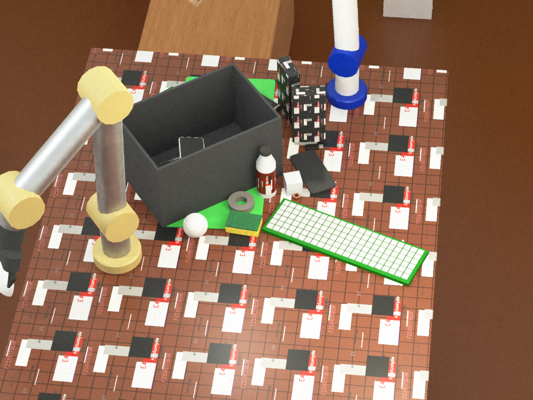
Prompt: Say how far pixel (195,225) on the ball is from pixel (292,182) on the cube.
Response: Approx. 0.31 m.

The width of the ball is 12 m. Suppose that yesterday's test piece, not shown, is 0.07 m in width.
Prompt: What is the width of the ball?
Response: 12 m can't be right. It looks like about 0.07 m.

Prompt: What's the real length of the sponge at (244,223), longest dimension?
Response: Approx. 0.09 m.

